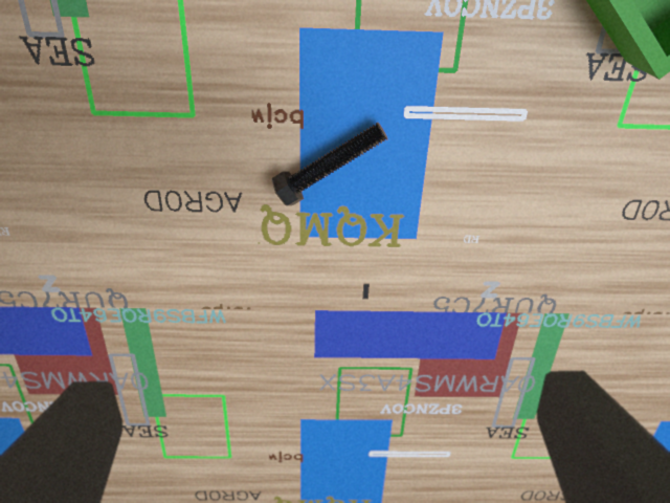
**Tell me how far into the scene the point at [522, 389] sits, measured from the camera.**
289mm.

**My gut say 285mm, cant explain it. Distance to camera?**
289mm.

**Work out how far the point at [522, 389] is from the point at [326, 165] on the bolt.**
167mm.

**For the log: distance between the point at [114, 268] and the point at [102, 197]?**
35mm.

